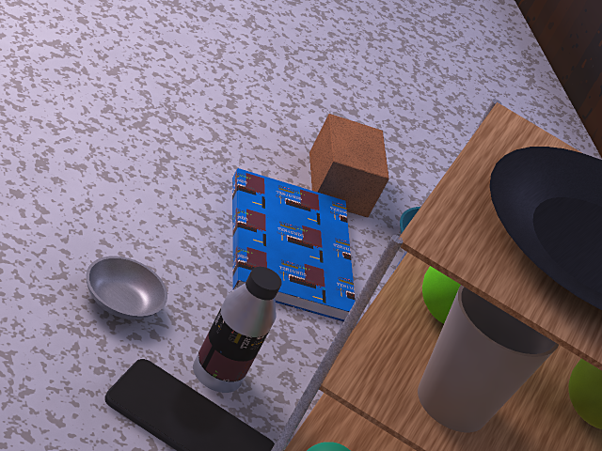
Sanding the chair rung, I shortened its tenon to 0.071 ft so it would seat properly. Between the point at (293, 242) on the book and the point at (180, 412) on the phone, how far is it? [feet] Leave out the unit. 1
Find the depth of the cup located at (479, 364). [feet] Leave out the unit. 4.2
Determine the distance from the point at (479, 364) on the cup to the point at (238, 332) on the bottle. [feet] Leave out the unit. 0.9
